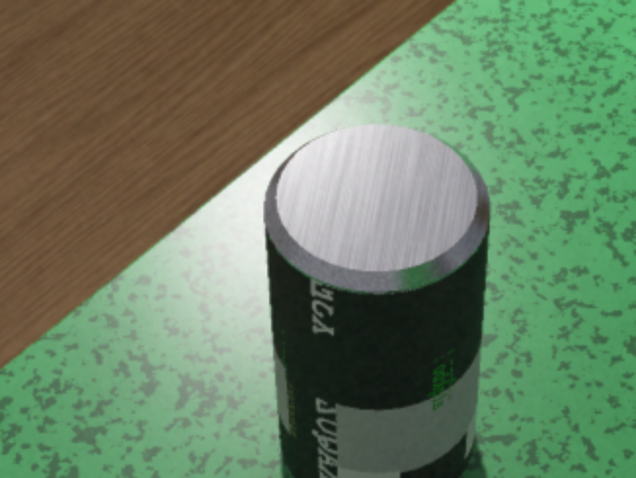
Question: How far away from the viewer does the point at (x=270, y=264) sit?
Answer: 533 millimetres

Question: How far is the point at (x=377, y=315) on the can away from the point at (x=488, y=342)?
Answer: 137 millimetres

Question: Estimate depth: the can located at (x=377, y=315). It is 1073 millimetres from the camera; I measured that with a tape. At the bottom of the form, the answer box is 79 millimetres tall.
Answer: 1073 millimetres

